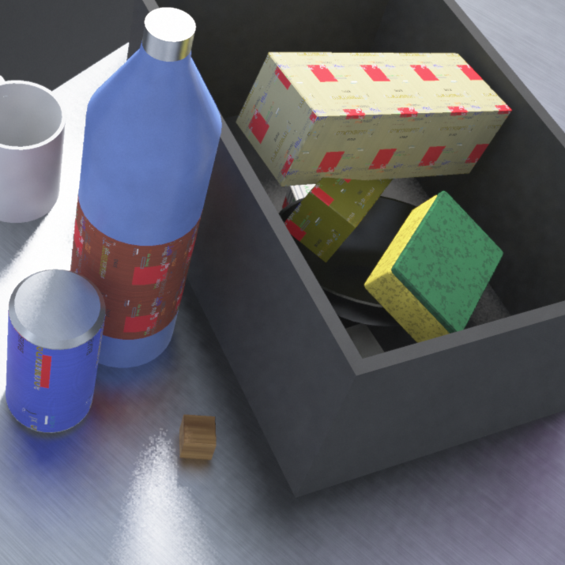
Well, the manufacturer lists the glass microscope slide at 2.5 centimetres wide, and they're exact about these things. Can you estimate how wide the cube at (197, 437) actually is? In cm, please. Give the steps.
Depth ≈ 79.1 cm
Opposite edges: (180, 435), (215, 438)
Size in the image = √((215 − 180)² + (438 − 435)²) = 35 px
Focal length ≈ 1090 px
Actual size = depth × size in the image / focal length = 79.1 × 35 / 1090 = 2.5 cm
